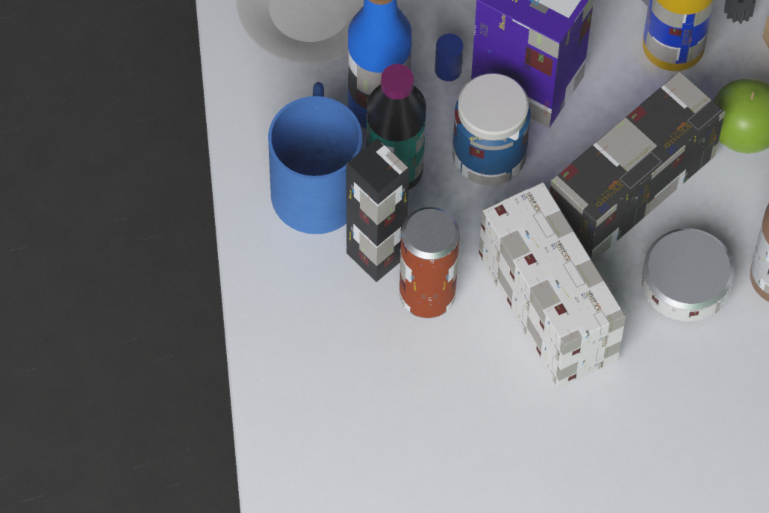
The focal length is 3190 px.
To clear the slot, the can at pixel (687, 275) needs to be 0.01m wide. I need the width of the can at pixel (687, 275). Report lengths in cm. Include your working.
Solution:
Depth ≈ 298.6 cm
Edge pixels: (644, 266), (731, 283)
Span in the image = √((731 - 644)² + (283 - 266)²) = 89 px
True span = depth × span in the image / focal length = 298.6 × 89 / 3190 = 8.3 cm
